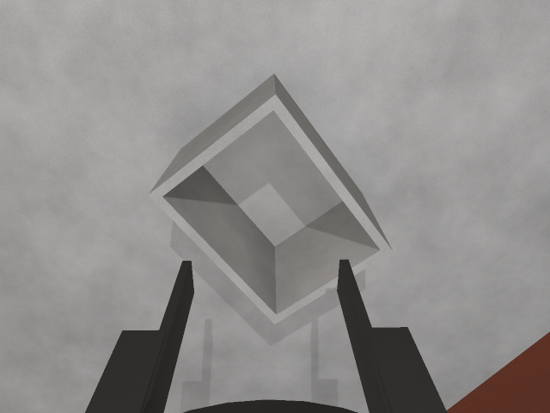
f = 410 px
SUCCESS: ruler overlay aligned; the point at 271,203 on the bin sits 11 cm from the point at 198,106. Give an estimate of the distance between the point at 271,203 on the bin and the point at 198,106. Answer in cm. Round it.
11 cm

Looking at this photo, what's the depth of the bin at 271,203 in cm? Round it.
38 cm

